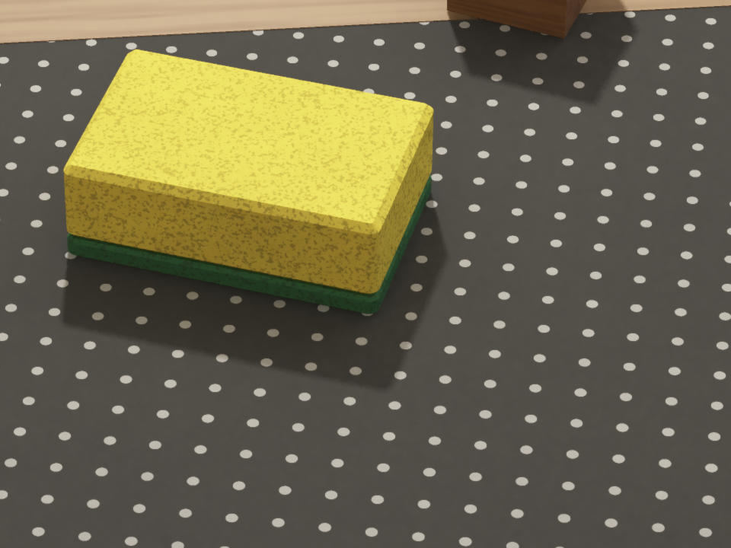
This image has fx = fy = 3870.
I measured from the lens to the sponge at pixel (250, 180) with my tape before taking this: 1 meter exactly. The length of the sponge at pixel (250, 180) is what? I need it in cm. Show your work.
Depth ≈ 100.0 cm, as given
Edges: (77, 145), (420, 213)
Span in the image = √((420 - 77)² + (213 - 145)²) = 350 px
True span = depth · span in the image / focal length = 100.0 · 350 / 3870 = 9.0 cm
